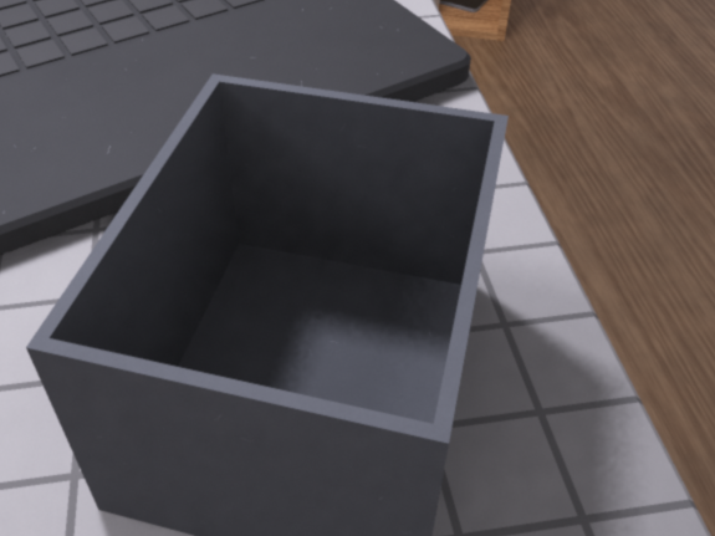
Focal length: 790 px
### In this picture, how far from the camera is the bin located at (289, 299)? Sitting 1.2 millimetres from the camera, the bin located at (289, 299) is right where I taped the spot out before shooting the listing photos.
It looks closer to 244 millimetres, so I'd double-check that 1.2 millimetres.

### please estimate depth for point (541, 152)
1349 millimetres.

